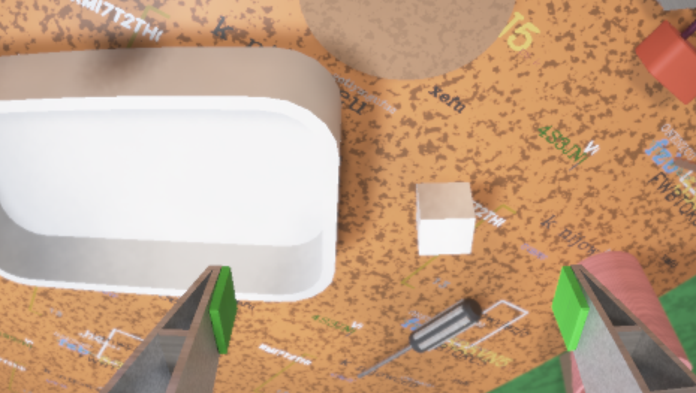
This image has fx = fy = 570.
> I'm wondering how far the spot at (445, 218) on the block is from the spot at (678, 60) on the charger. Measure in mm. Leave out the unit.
157
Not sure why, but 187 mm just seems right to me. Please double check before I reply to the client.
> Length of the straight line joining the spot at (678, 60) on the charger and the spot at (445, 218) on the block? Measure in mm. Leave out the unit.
157
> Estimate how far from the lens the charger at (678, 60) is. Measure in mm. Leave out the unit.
244
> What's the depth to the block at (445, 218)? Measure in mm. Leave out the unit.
325
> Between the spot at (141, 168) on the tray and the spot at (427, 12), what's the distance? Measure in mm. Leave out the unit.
194
